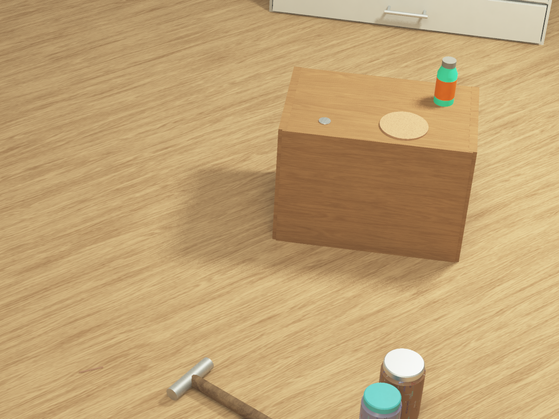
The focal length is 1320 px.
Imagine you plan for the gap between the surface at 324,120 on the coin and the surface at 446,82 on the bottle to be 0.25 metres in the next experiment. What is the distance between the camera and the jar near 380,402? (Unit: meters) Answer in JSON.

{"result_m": 2.36}

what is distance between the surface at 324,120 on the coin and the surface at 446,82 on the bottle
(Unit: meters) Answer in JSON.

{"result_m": 0.27}

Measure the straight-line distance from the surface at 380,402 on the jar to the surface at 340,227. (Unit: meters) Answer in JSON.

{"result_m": 0.59}

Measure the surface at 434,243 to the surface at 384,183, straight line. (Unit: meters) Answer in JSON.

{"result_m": 0.19}

